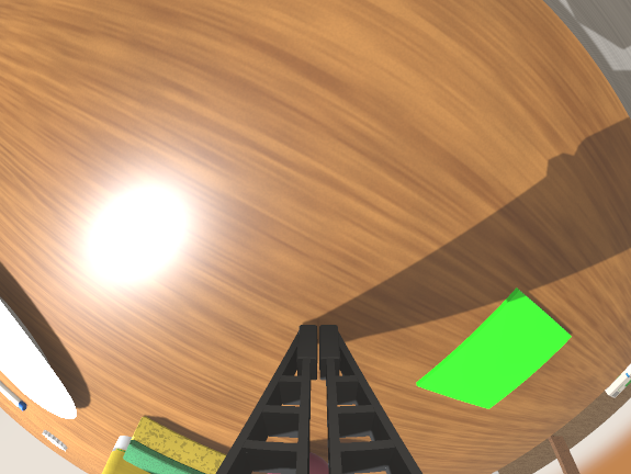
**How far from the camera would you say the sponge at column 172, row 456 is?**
5.8 inches

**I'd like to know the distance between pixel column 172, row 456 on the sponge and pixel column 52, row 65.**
9.2 inches

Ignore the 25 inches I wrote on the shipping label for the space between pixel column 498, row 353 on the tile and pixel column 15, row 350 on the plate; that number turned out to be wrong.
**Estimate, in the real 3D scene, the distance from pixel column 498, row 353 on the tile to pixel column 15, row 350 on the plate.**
14 inches

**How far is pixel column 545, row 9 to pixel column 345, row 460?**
6 inches

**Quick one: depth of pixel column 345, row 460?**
2.4 inches

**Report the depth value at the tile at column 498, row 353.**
4.5 inches

